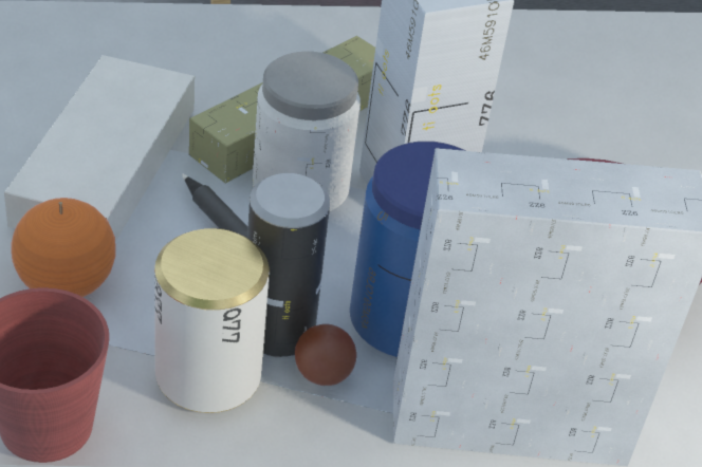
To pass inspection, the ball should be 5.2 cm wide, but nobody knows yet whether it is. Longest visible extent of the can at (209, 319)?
It's about 12.6 cm long.
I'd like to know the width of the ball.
Close to 4.2 cm.
